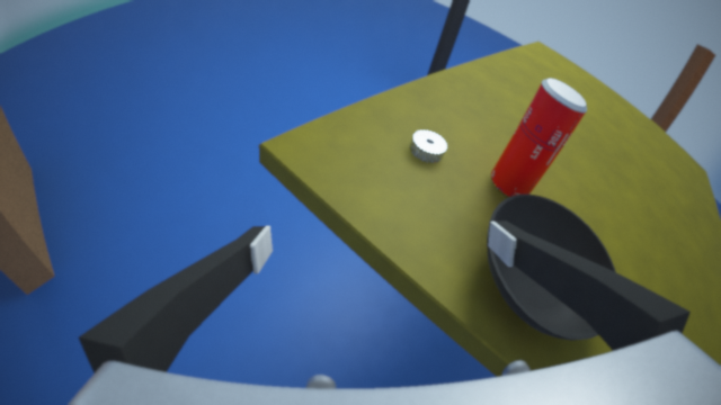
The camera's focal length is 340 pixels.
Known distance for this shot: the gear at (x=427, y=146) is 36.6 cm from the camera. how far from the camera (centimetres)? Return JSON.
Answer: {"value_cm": 36.6}
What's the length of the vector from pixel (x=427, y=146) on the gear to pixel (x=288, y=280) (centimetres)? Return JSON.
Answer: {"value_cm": 97.6}
